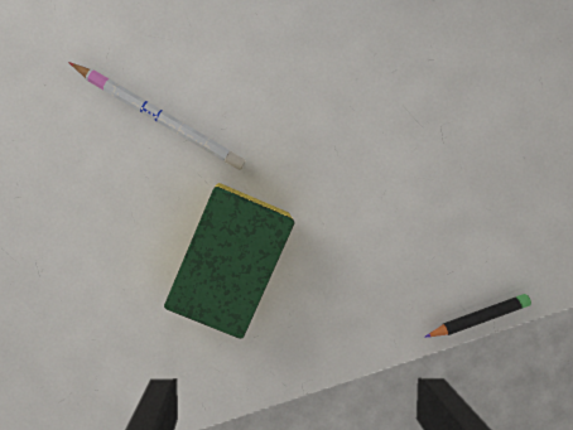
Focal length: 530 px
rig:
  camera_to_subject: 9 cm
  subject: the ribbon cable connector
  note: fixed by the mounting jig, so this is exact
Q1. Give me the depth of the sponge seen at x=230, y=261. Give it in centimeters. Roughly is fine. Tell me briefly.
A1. That's 36 cm.

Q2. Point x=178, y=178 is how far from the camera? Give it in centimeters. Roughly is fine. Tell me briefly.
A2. Estimated at 39 cm.

